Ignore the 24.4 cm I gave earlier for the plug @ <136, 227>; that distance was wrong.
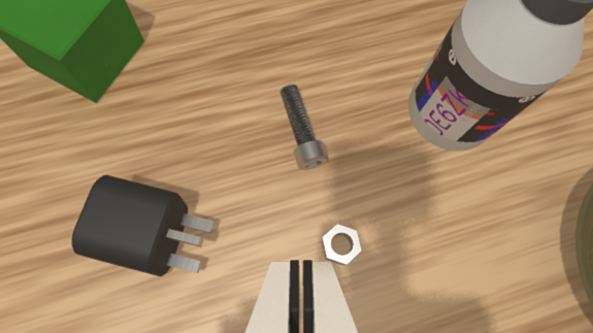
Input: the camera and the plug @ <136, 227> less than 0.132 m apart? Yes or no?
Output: No.
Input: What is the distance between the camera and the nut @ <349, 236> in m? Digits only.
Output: 0.247
